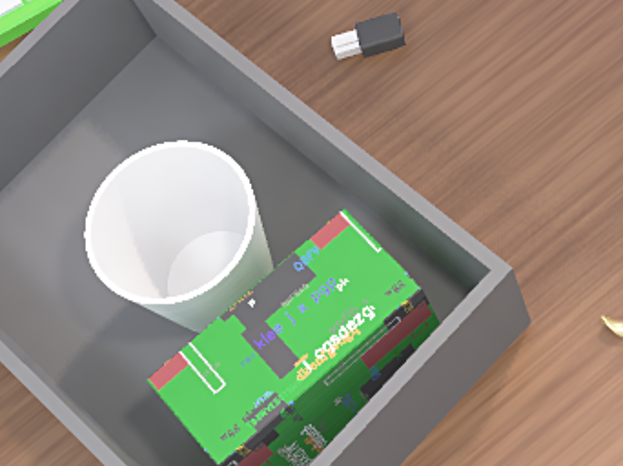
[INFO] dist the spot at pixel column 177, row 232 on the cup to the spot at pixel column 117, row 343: 6.9 centimetres
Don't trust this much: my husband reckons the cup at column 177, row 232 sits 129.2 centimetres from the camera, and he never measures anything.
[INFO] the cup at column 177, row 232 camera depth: 83.5 centimetres
